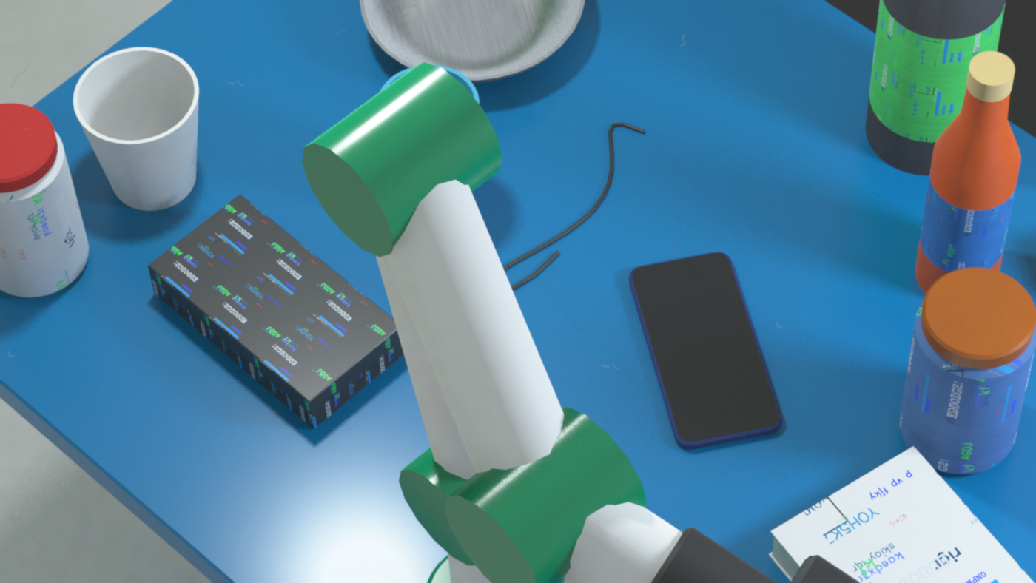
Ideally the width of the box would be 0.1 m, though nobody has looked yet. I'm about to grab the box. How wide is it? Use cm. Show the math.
Depth ≈ 198.0 cm
Opposite edges: (233, 359), (319, 258)
Size in pixels = √((319 - 233)² + (359 - 258)²) = 133 px
Focal length ≈ 2760 px
Physical size = depth × size in pixels / focal length = 198.0 × 133 / 2760 = 9.5 cm
